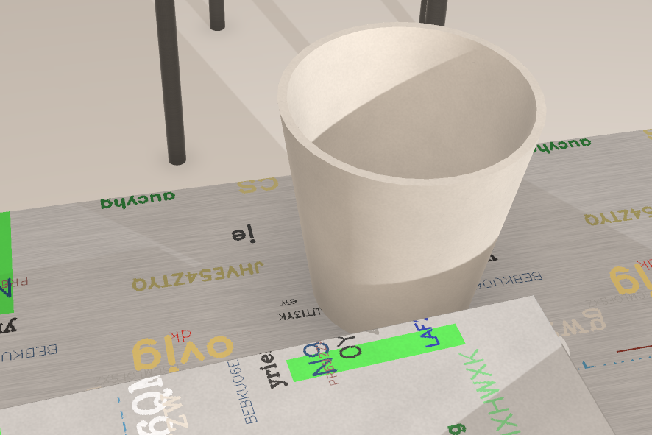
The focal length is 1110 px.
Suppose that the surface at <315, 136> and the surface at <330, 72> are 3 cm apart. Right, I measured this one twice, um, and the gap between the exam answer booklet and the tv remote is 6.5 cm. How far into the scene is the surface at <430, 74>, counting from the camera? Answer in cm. approximately 51 cm
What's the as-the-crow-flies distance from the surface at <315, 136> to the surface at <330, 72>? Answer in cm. 3 cm
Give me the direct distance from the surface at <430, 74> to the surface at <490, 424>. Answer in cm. approximately 19.6 cm
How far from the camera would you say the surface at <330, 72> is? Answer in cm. approximately 49.7 cm
